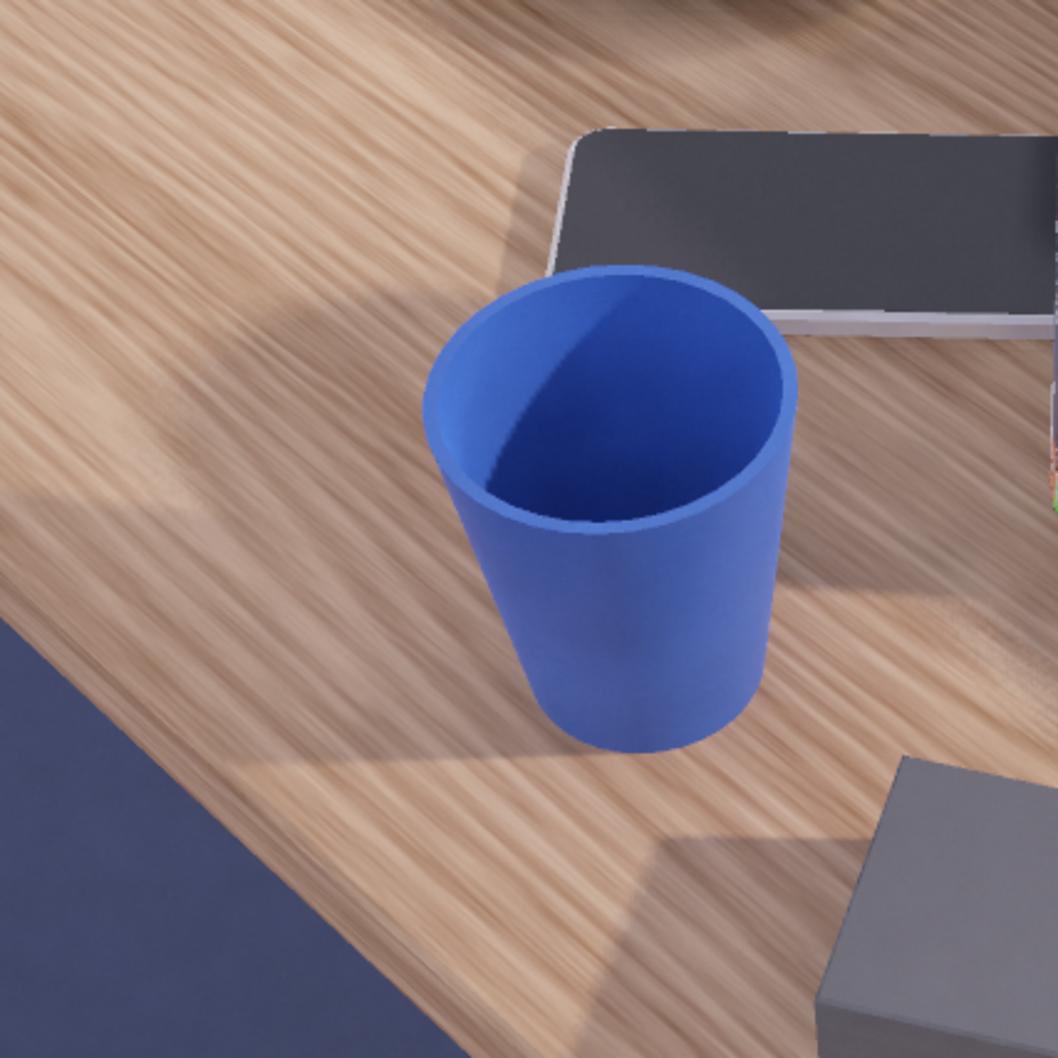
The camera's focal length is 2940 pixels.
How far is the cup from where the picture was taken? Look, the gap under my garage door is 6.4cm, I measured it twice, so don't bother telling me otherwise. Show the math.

True span ≈ 10.2 cm
Opposite edges: (558, 276), (740, 710)
Span in pixels = sqrt((740 - 558)^2 + (710 - 276)^2) = 471 px
Depth = focal length * true span / span in pixels = 2940 * 10.2 / 471 = 63.7 cm
